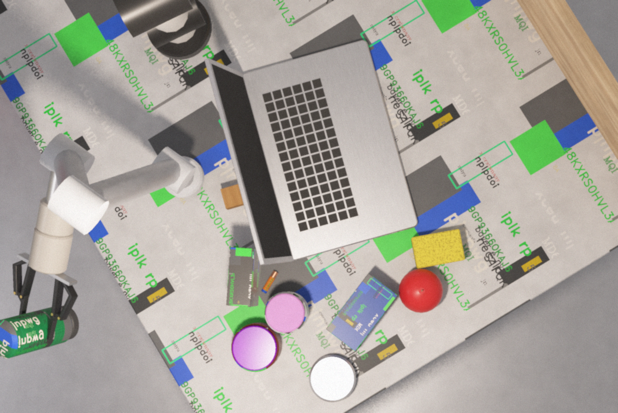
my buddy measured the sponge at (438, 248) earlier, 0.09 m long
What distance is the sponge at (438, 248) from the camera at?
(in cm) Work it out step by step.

Physical size = 9.0 cm, as given
Edges: (413, 253), (462, 244)
Apparent size = √((462 − 413)² + (253 − 244)²) = 50 px
Focal length ≈ 1280 px
Depth = focal length × physical size ÷ apparent size = 1280 × 9.0 ÷ 50 = 230.4 cm
